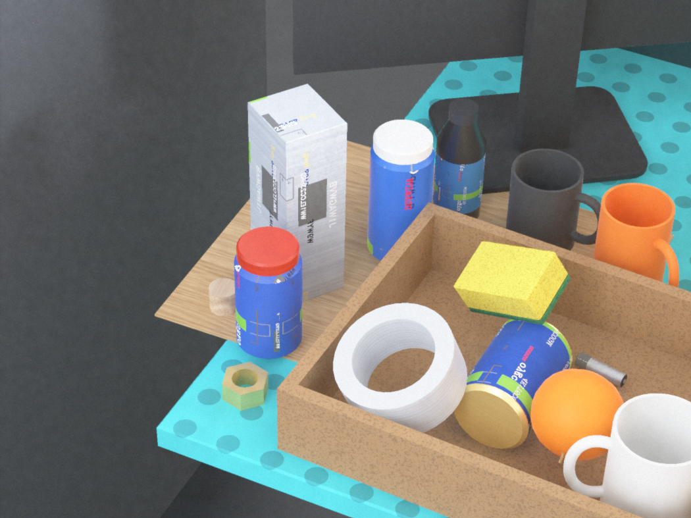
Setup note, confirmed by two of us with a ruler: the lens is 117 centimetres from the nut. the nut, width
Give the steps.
Depth = 117.0 cm (given)
Edge pixels: (222, 387), (268, 385)
Apparent size = sqrt((268 - 222)**2 + (387 - 385)**2) = 46 px
Focal length ~ 1700 px
Real size = depth * apparent size / focal length = 117.0 * 46 / 1700 = 3.2 cm
